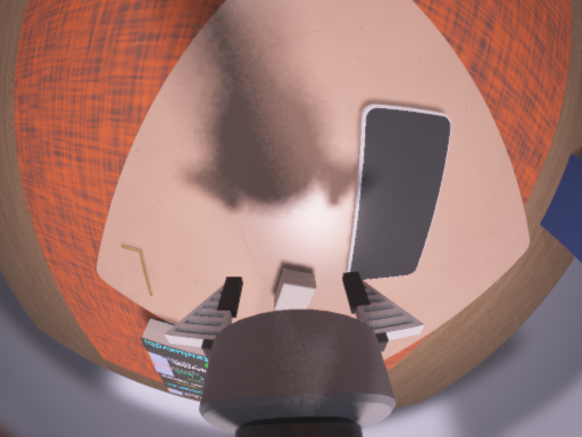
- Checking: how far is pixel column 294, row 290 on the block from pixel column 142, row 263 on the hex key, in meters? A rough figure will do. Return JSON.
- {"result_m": 0.16}
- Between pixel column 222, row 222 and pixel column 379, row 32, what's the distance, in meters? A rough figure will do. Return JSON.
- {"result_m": 0.18}
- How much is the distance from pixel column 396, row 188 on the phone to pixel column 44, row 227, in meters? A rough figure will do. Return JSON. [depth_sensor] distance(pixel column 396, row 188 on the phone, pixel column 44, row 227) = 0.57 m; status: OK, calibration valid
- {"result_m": 0.57}
